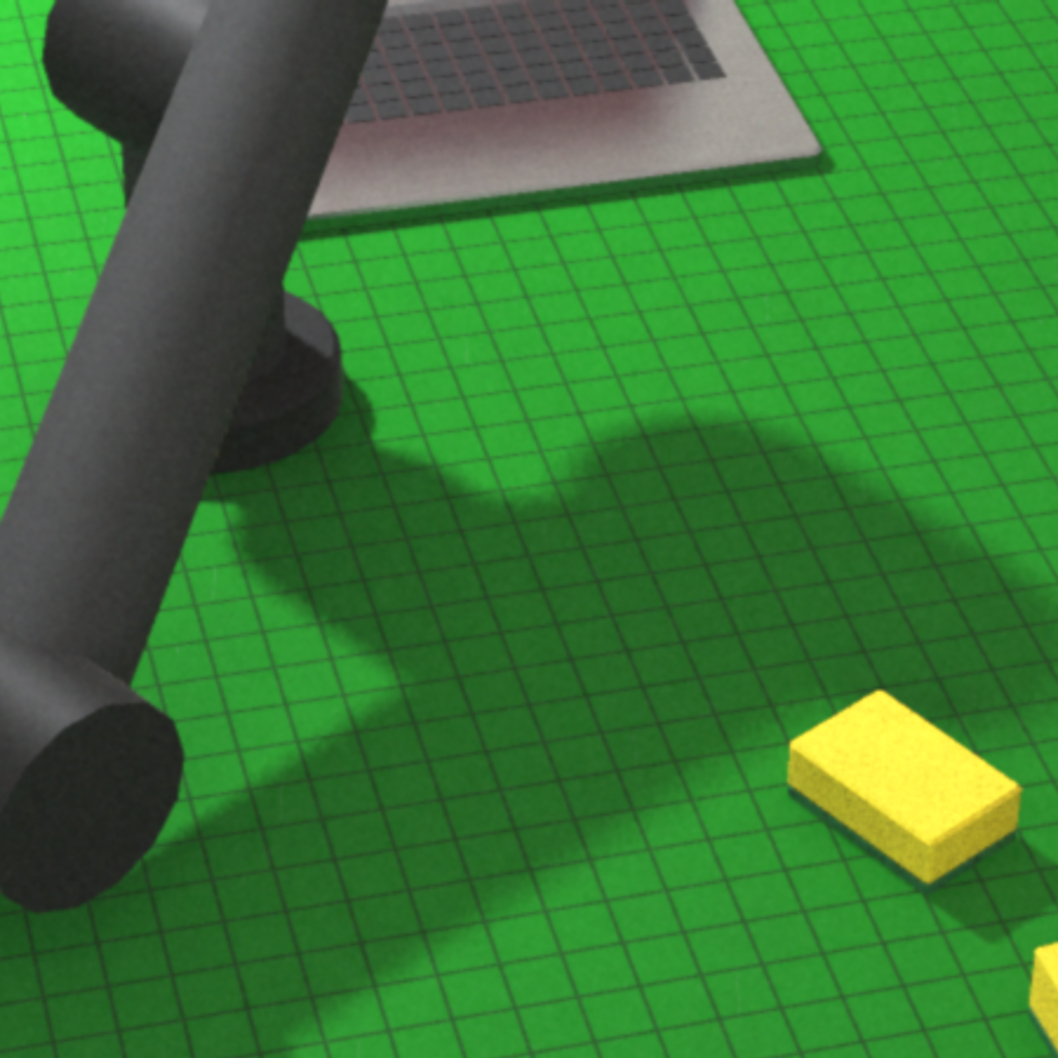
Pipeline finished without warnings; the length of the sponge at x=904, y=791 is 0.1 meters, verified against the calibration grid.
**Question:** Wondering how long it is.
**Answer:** The true length of the sponge at x=904, y=791, not its pixel size, is 0.1 meters.

